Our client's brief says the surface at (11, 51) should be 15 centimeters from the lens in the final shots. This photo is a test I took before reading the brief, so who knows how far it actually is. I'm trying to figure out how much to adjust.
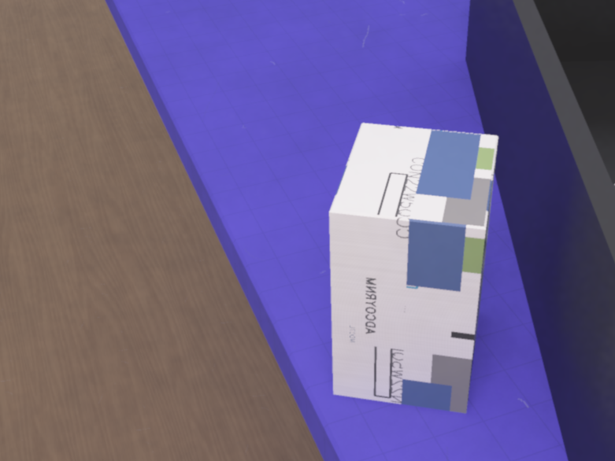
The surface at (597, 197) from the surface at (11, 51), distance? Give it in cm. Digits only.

258

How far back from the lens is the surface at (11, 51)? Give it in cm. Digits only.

272

